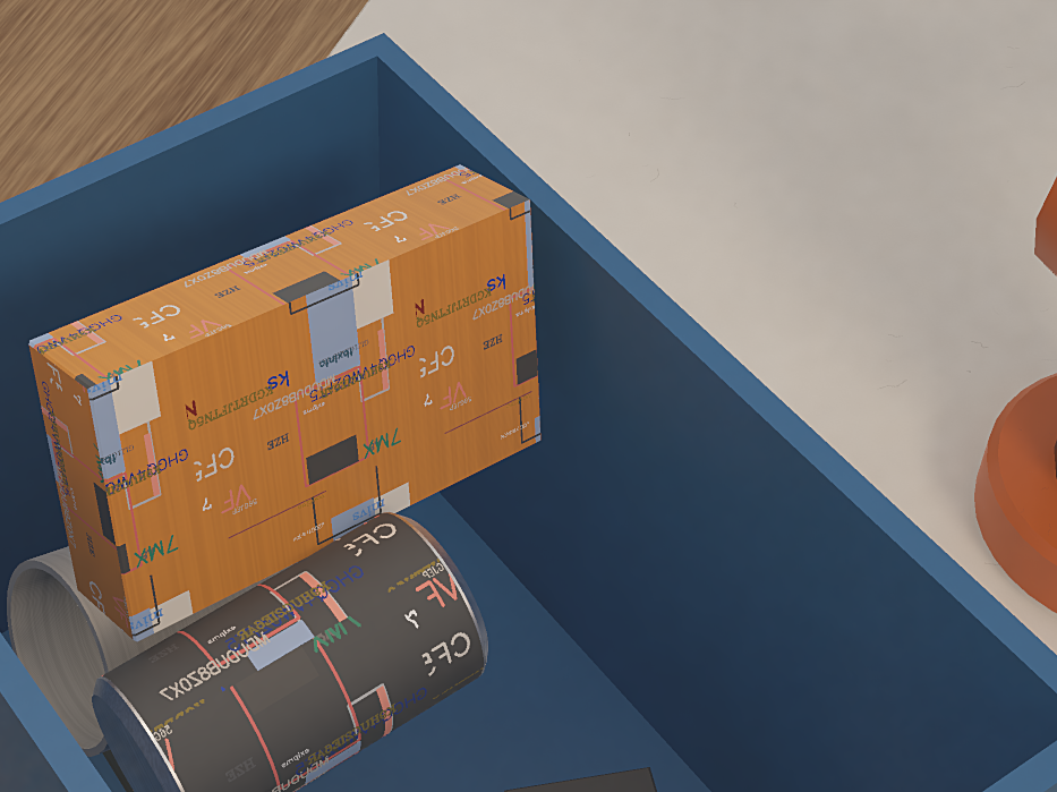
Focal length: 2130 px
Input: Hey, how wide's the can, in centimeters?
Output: 6cm.
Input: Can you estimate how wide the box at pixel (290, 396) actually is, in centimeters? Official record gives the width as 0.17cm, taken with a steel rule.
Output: About 10cm, going by the photo. Is 0.17cm a typo?
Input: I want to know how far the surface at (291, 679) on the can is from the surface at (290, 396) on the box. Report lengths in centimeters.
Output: 9cm.
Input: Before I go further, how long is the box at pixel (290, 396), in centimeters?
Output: 18cm.
